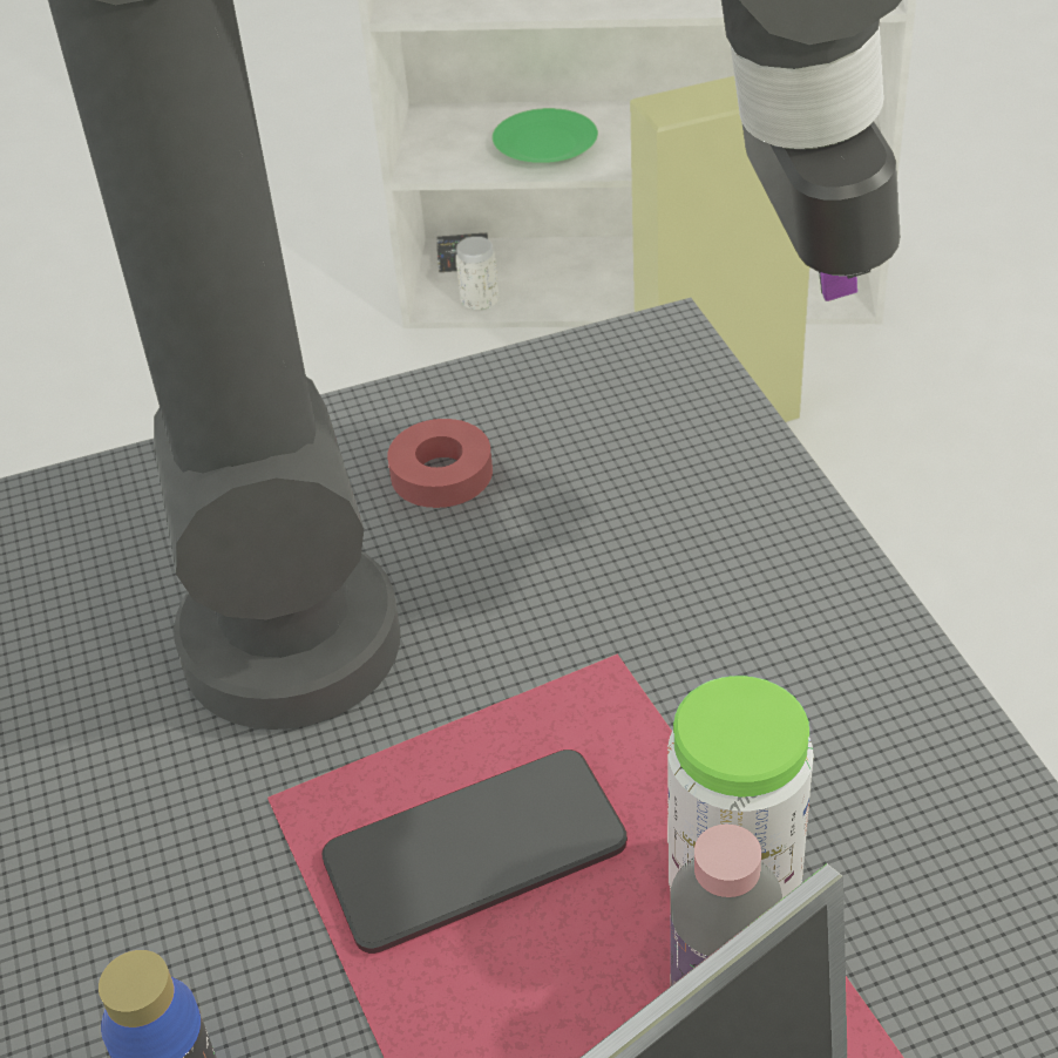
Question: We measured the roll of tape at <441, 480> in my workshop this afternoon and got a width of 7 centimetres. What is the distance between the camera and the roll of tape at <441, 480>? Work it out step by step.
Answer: Physical size ≈ 7.0 cm, as given
Edges: (389, 471), (490, 454)
Apparent size = √((490 − 389)² + (471 − 454)²) = 102 px
Focal length ≈ 1630 px
Distance from the camera = focal length × physical size ÷ apparent size = 1630 × 7.0 ÷ 102 = 111.9 cm
